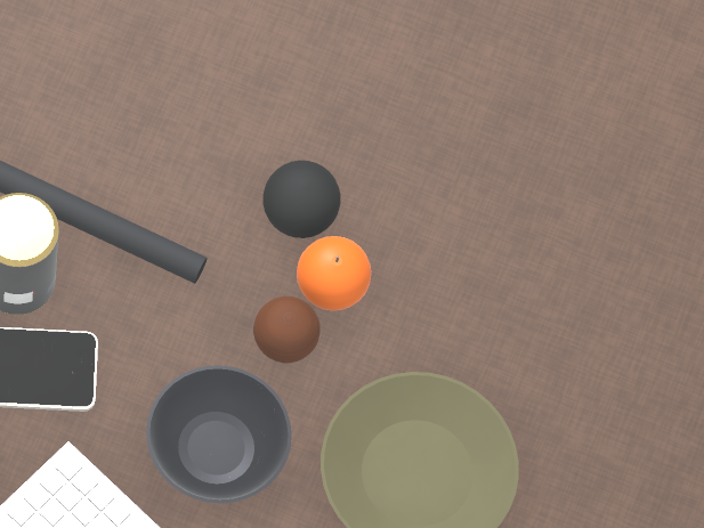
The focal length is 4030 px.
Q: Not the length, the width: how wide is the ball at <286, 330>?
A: 0.06 m
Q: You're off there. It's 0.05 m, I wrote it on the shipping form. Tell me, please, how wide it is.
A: 0.05 m
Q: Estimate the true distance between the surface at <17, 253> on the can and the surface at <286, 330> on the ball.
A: 0.22 m
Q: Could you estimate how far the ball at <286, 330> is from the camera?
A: 3.04 m
